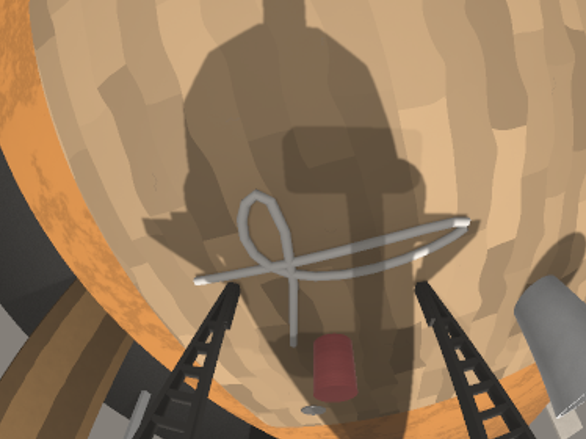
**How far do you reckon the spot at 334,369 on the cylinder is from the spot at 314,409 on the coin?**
13.9 centimeters

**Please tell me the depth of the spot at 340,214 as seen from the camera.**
12.6 centimeters

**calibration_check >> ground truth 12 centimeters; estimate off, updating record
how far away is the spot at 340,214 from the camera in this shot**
12 centimeters

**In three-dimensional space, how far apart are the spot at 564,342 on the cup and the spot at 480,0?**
18.6 centimeters

